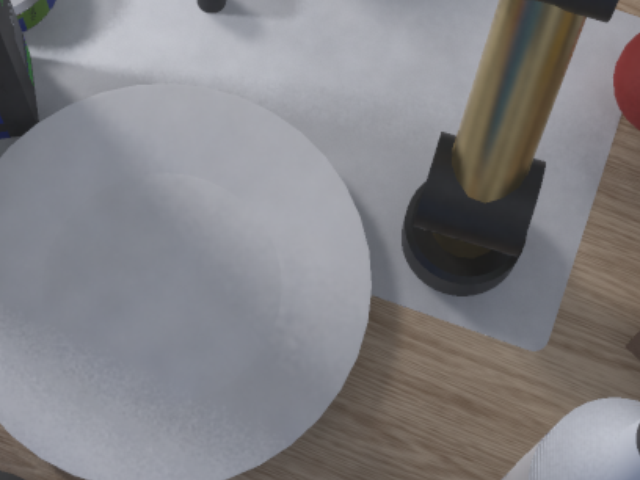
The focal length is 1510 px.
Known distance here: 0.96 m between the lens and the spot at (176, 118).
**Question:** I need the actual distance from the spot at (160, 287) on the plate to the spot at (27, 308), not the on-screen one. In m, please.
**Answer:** Approx. 0.08 m

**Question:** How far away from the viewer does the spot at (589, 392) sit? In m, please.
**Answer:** Approx. 0.93 m

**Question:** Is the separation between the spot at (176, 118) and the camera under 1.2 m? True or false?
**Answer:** True

